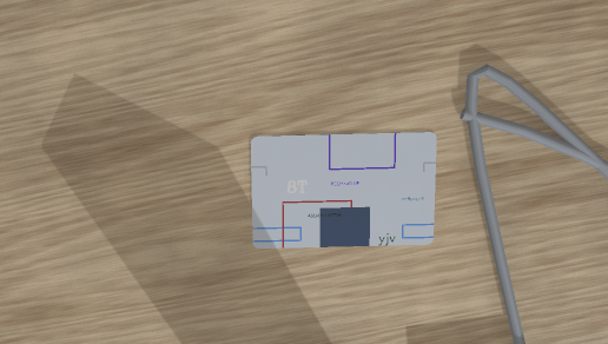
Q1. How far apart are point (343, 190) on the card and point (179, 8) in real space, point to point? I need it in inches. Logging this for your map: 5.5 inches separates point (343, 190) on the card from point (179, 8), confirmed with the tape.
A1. 5.5

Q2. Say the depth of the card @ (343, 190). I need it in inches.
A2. 15.6

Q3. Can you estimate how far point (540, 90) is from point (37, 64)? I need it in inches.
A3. 11.3

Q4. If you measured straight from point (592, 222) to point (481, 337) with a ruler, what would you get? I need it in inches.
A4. 3.7

